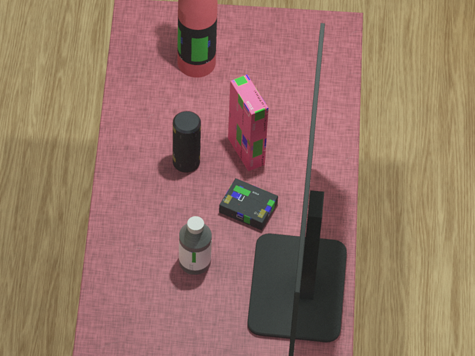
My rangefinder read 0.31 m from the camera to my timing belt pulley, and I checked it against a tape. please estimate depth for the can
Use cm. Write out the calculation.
True span ≈ 5.2 cm
Endpoints: (173, 141), (200, 142)
Apparent span = √((200 − 173)² + (142 − 141)²) = 27 px
Focal length ≈ 2100 px
Depth = focal length × true span / apparent span = 2100 × 5.2 / 27 = 404.4 cm
